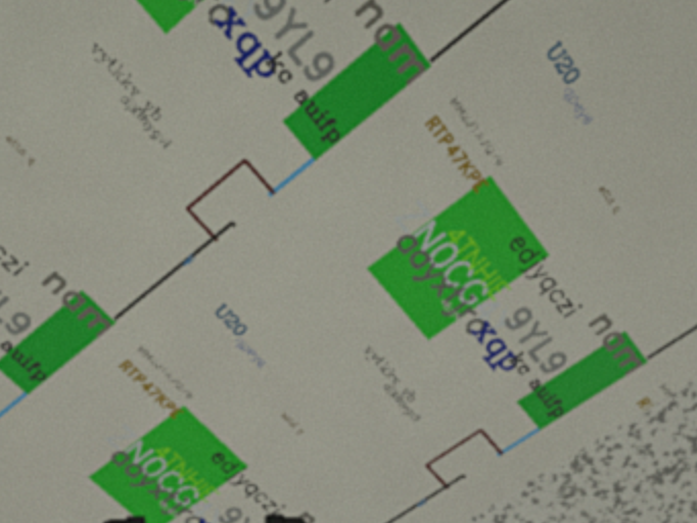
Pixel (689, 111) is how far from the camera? ~16.8 cm.
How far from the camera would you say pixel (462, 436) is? ~19.4 cm.
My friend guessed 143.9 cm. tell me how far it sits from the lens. ~19.4 cm.
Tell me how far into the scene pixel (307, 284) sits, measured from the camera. ~17.4 cm.
